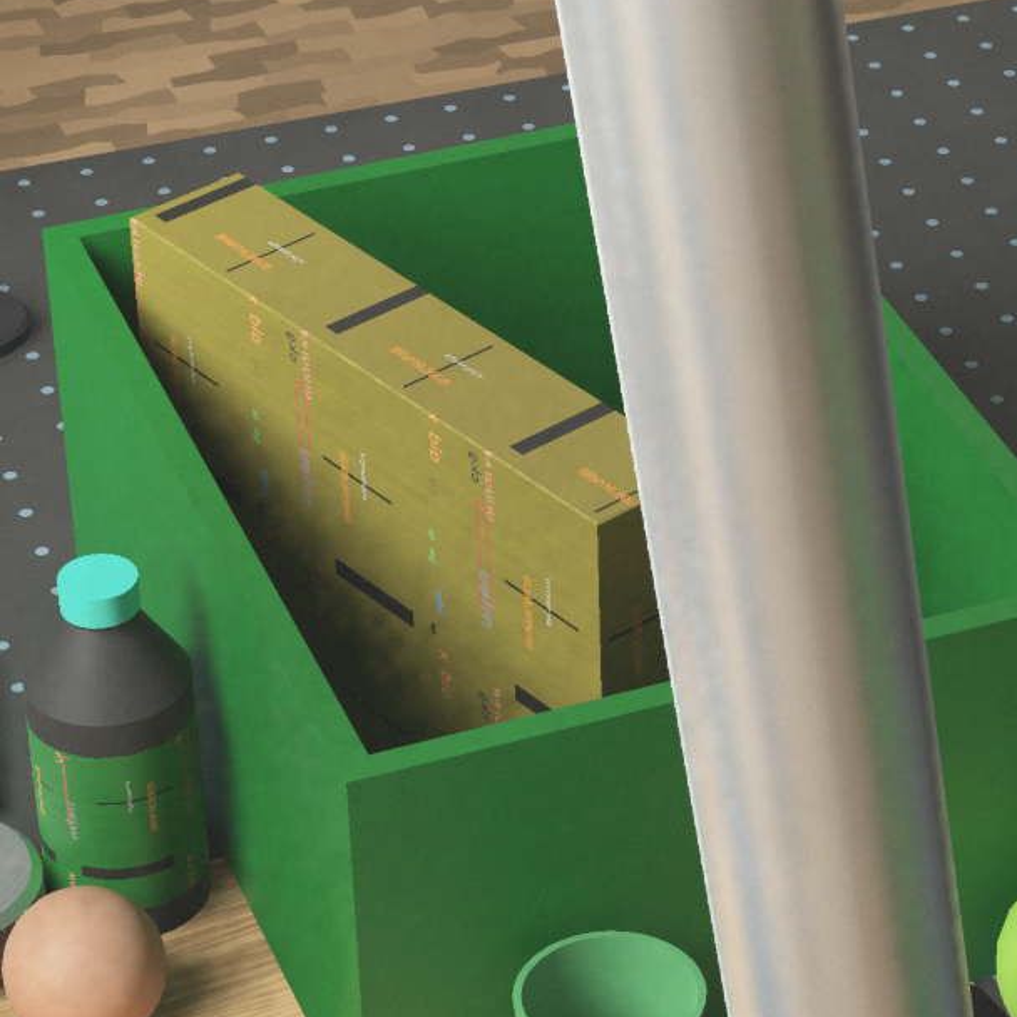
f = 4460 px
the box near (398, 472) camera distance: 1.72 metres
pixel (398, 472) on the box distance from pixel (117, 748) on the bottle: 0.15 metres
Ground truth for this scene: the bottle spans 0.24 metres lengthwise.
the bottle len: 0.24 metres
